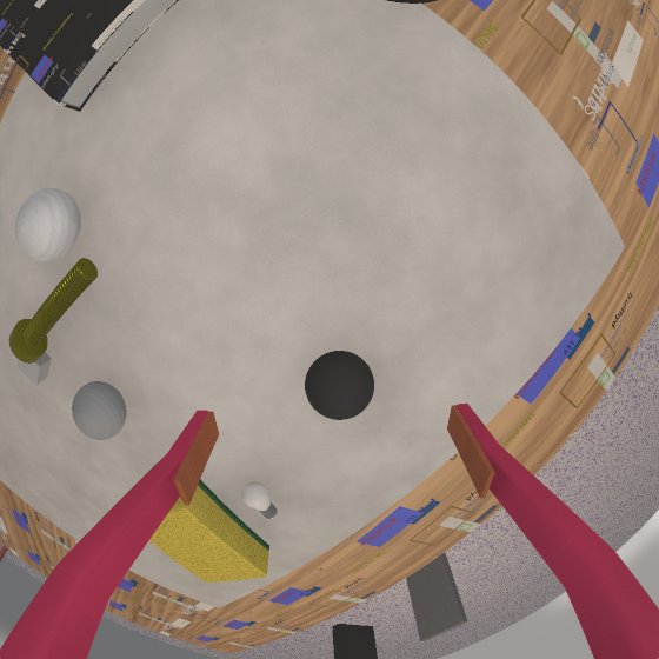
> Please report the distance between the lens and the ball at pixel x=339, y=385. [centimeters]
Maybe 15.4 cm.
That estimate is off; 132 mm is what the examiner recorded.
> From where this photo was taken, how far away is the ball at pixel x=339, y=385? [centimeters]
The stated value is 13.2 cm.
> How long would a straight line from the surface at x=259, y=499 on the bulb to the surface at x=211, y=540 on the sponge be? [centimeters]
5 cm
